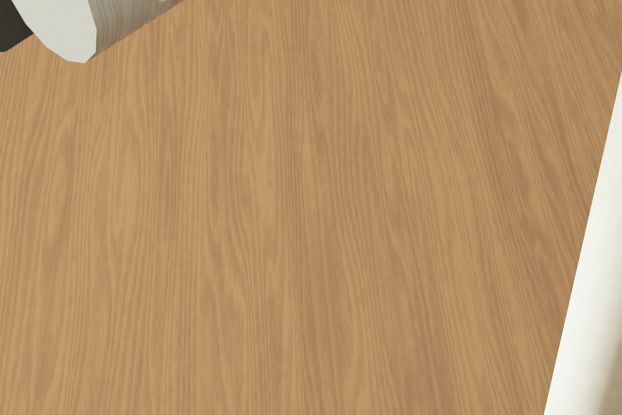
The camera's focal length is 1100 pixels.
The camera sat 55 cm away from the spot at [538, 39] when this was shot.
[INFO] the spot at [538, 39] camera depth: 55 cm.
